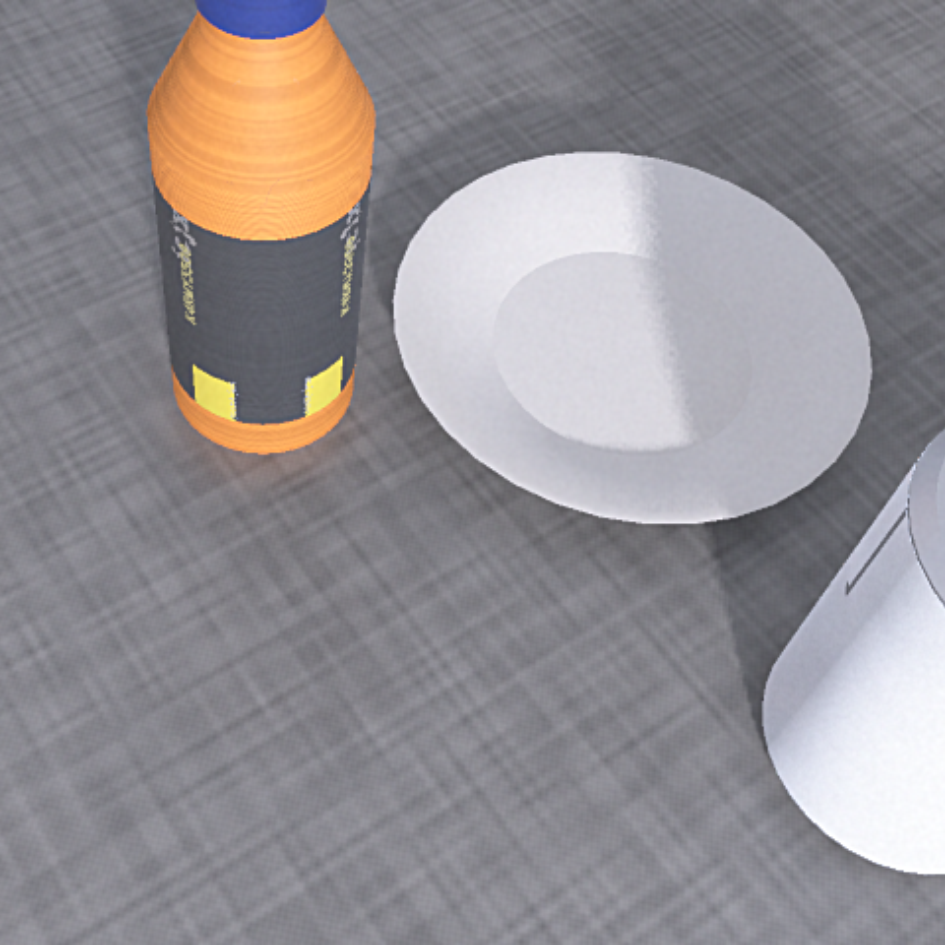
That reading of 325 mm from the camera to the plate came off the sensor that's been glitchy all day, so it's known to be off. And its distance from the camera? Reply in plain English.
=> It's about 438 mm away.
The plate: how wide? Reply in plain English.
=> Roughly 148 mm.
